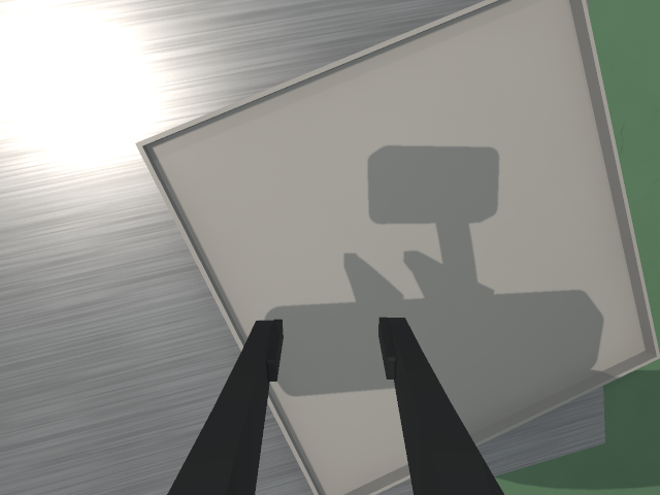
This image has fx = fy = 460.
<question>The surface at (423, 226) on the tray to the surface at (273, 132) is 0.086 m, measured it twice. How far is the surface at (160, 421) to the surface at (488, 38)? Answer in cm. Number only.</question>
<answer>24.5</answer>
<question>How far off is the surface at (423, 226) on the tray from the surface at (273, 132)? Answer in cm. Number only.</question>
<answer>8.6</answer>
